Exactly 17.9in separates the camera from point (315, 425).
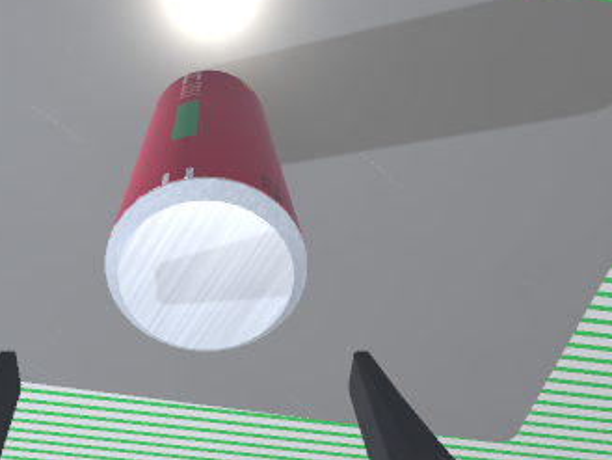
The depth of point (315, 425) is 17.9in.
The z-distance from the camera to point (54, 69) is 11.5in.
